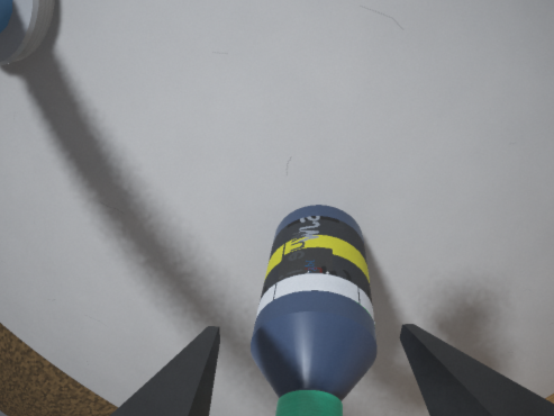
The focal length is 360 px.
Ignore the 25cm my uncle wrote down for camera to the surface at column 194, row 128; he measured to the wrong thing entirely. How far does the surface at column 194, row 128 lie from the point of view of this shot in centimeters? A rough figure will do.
22cm.
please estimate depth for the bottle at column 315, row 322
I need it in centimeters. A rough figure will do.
15cm.
